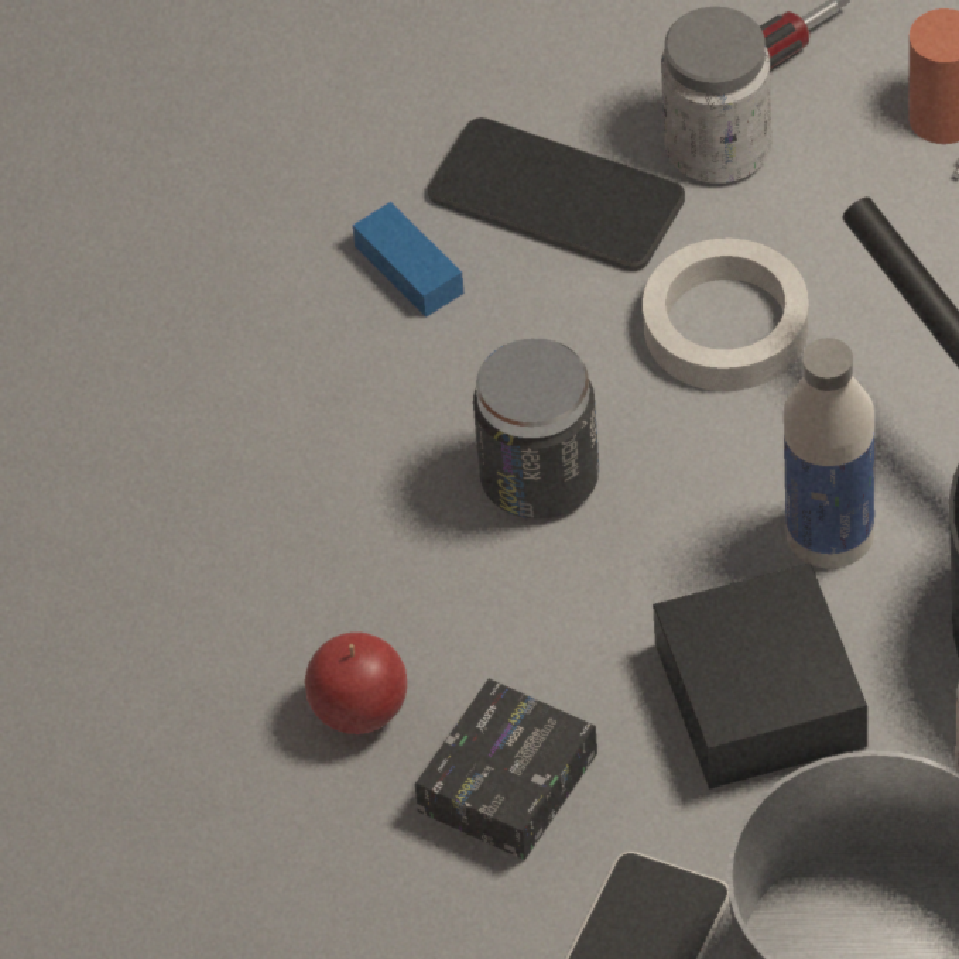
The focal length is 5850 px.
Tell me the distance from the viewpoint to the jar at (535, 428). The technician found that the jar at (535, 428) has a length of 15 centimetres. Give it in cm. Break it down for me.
Actual size = 15.0 cm (your figure)
Edges: (529, 338), (541, 517)
Apparent size = √((541 - 529)² + (517 - 338)²) = 179 px
Depth = focal length · actual size / apparent size = 5850 · 15.0 / 179 = 490.2 cm
